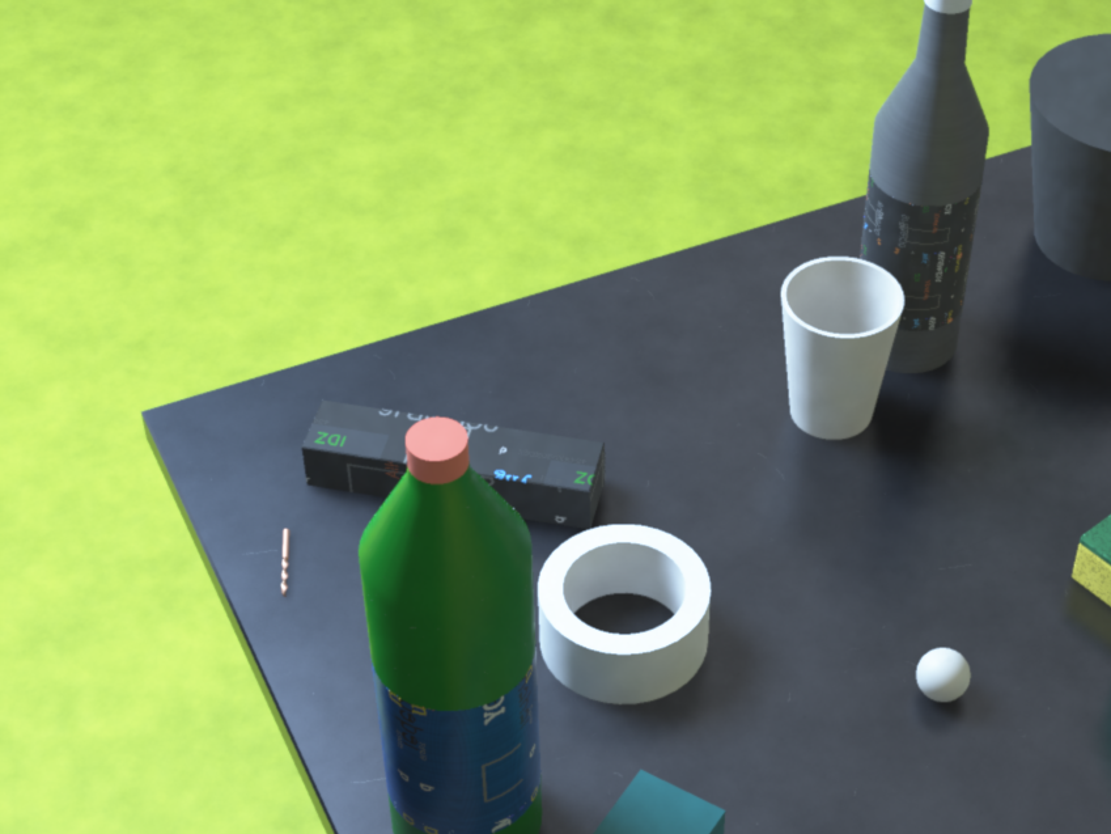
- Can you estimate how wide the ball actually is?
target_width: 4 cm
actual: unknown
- 3 cm
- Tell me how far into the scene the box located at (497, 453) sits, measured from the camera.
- 145 cm
